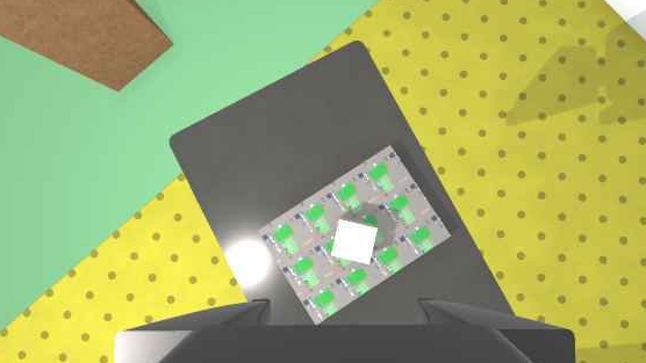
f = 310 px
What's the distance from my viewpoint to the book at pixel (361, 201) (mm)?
Around 452 millimetres.
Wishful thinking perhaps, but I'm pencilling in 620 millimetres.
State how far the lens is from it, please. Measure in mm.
Around 452 millimetres.
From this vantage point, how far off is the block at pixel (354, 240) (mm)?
Around 389 millimetres.
